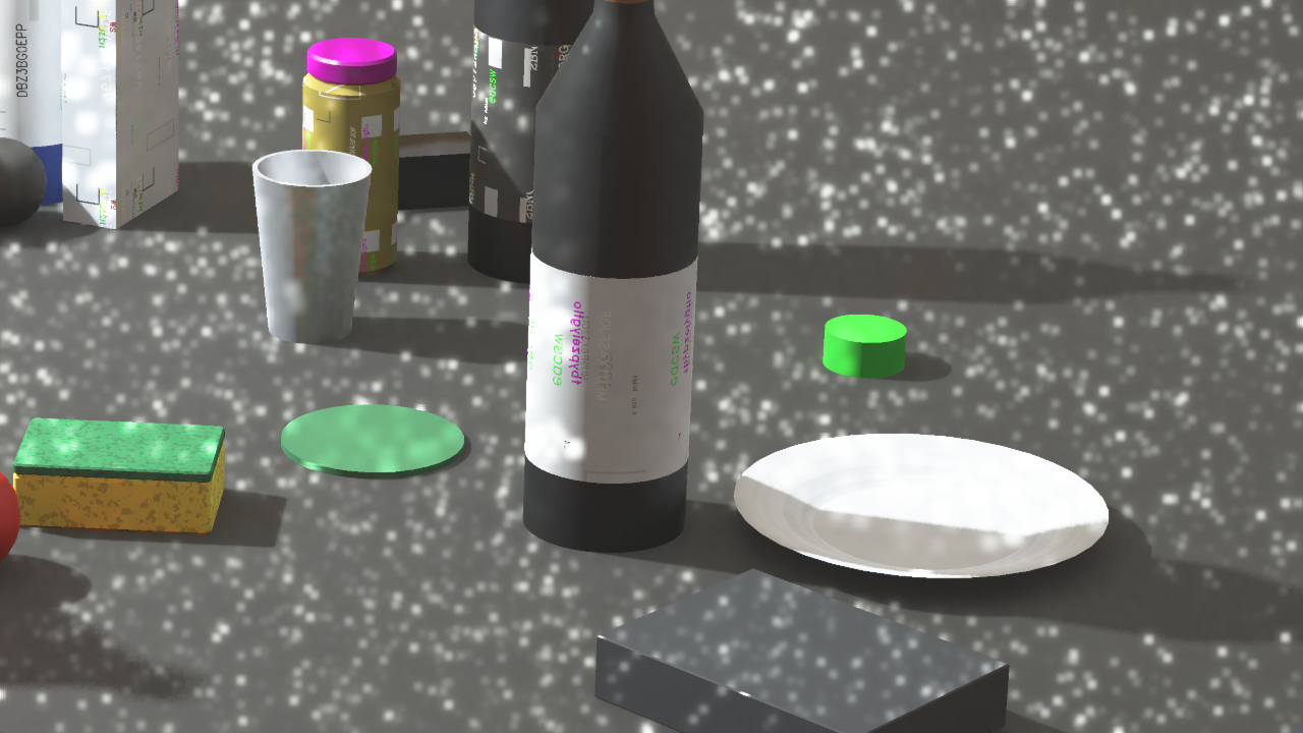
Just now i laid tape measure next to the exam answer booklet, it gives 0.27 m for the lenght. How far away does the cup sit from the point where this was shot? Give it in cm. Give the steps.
Physical span ≈ 11.8 cm
Edges: (312, 150), (312, 343)
Span in the image = 343 - 150 = 193 px
Focal length ≈ 4350 px
Distance = focal length * physical span / span in the image = 4350 * 11.8 / 193 = 266.0 cm
